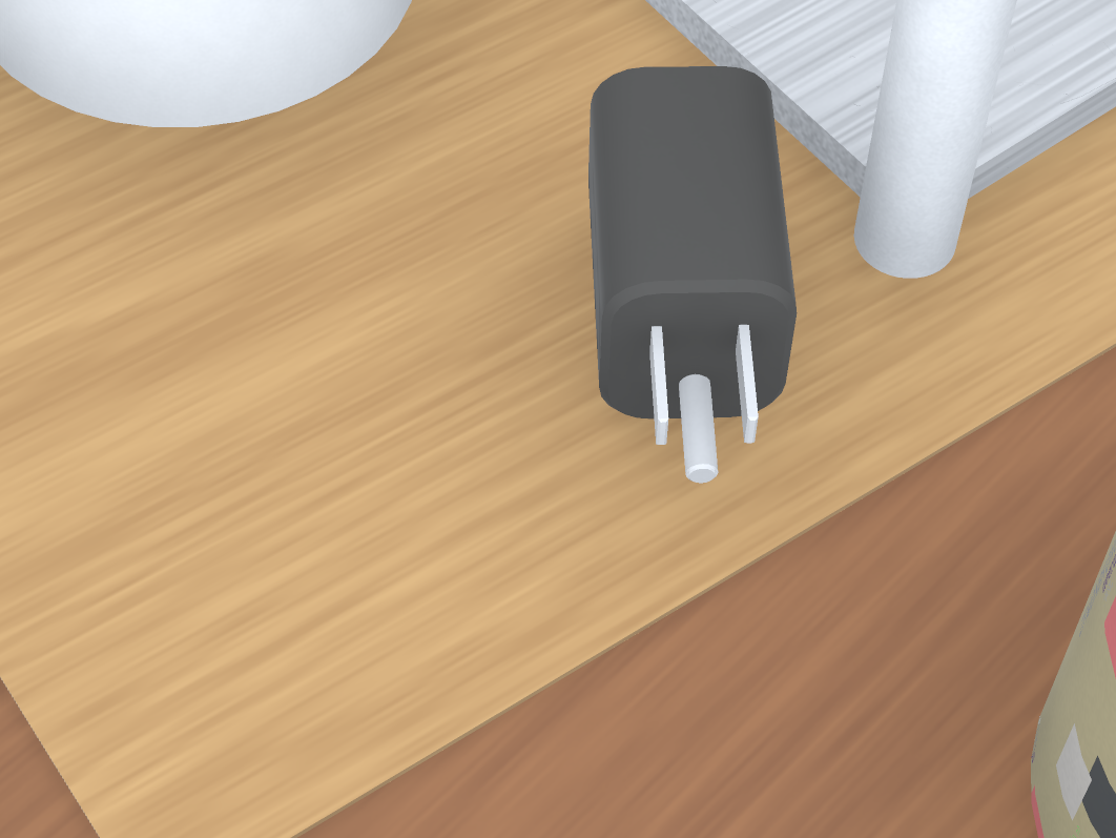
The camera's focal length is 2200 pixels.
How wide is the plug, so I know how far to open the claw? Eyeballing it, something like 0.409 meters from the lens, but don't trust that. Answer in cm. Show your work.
Depth ≈ 32.0 cm
Opposite edges: (594, 279), (791, 268)
Span in pixels = √((791 - 594)² + (279 - 268)²) = 197 px
True span = depth × span in pixels / focal length = 32.0 × 197 / 2200 = 2.9 cm
